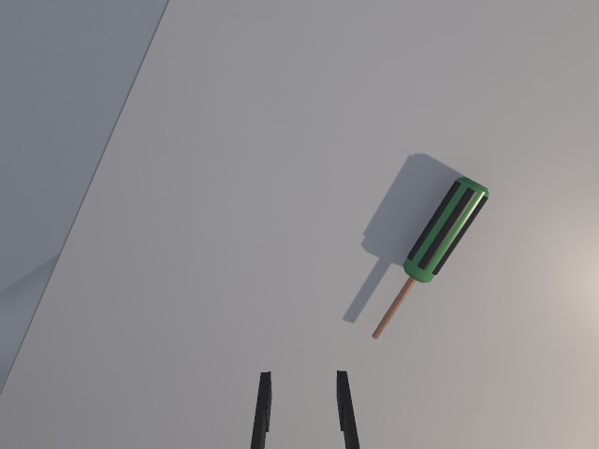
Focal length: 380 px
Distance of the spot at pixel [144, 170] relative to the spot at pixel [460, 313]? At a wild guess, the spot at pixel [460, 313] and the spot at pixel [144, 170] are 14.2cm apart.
25.6cm
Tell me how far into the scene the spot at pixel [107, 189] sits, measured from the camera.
26.7cm
